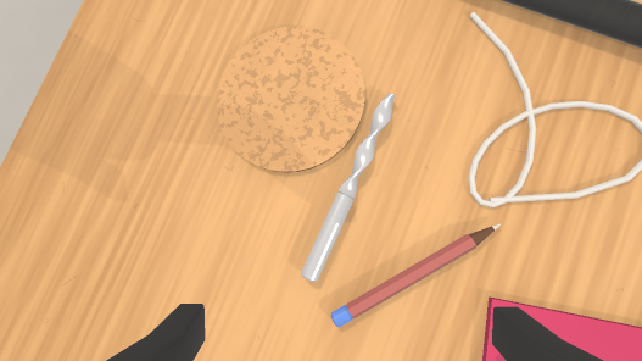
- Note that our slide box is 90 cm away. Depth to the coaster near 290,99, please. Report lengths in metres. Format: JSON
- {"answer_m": 0.203}
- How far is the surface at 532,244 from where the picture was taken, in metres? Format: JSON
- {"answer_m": 0.184}
